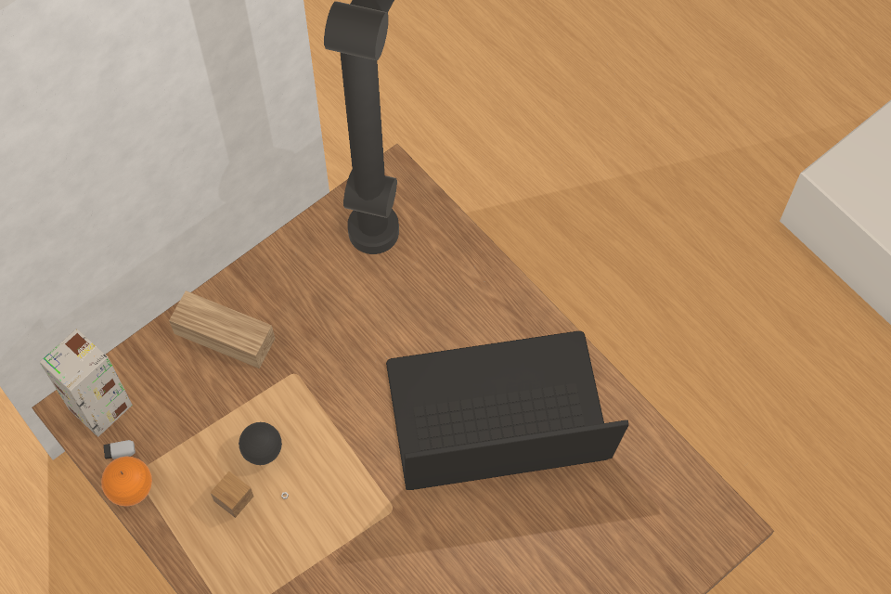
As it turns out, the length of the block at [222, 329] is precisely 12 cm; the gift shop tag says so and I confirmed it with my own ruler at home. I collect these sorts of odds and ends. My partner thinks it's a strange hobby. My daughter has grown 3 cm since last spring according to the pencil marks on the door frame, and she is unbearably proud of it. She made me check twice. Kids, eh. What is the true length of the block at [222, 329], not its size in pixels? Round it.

12 cm

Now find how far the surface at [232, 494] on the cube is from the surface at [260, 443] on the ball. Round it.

6 cm

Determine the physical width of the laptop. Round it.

24 cm

